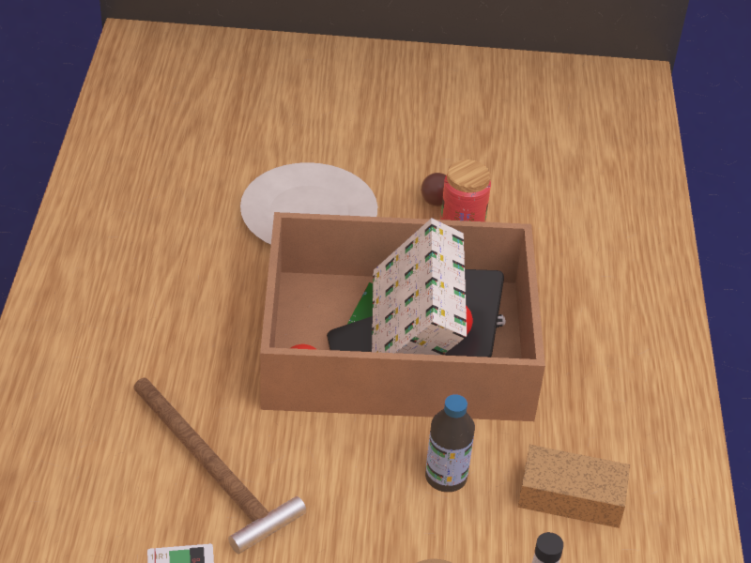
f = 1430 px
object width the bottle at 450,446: 0.06 m
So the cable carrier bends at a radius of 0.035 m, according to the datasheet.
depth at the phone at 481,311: 2.19 m
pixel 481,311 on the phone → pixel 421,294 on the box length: 0.17 m
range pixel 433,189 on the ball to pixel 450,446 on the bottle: 0.6 m
